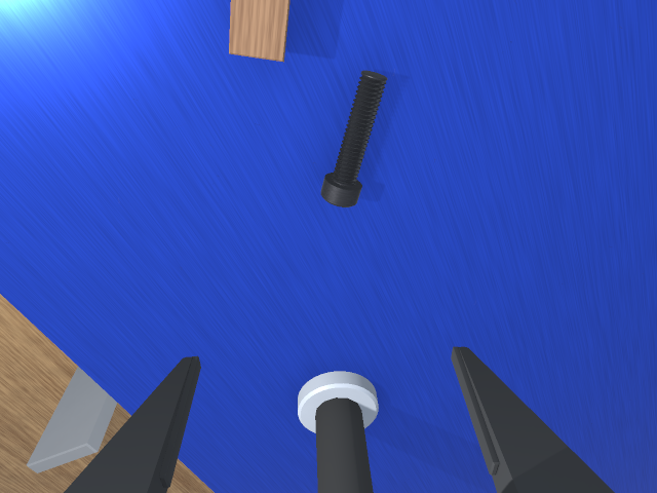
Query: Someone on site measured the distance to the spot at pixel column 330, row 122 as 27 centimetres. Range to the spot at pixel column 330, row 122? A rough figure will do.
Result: 27 centimetres
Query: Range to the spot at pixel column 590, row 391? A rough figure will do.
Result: 41 centimetres
